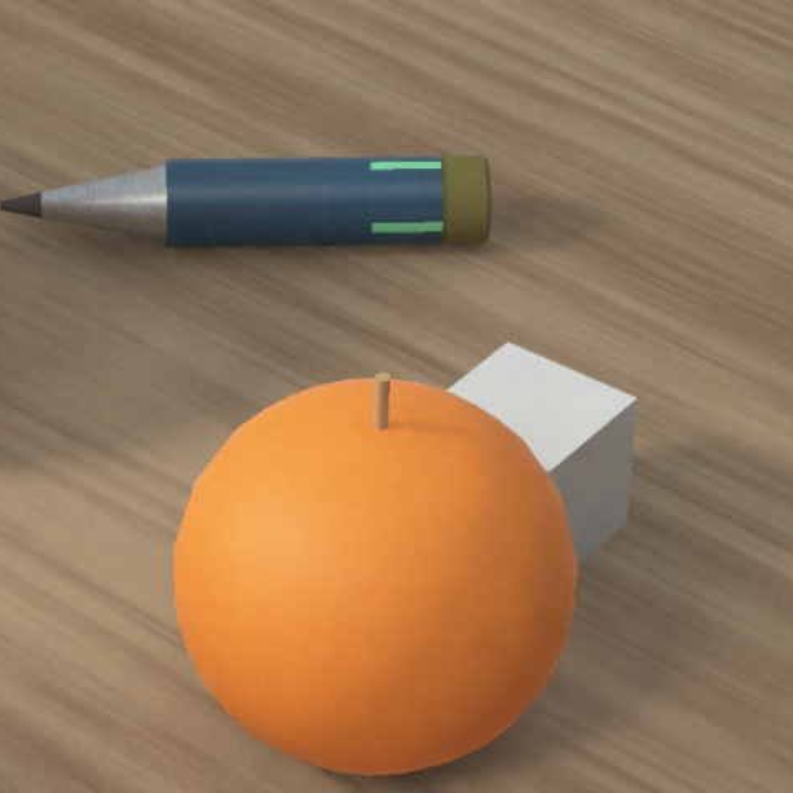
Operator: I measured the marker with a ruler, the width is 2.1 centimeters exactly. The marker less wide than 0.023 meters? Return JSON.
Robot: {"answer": true}
